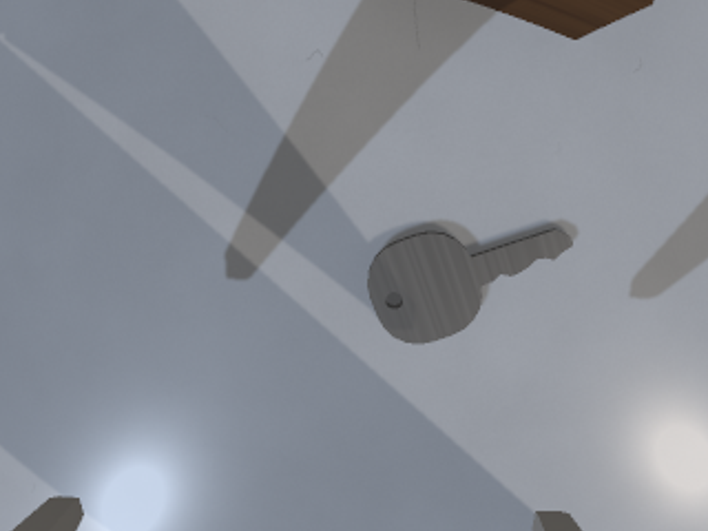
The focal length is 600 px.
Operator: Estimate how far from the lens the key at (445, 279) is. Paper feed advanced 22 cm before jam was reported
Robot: Approx. 13.6 cm.
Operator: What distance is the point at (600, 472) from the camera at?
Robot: Approx. 14.7 cm.
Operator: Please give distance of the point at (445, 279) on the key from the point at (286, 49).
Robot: Approx. 6.4 cm.
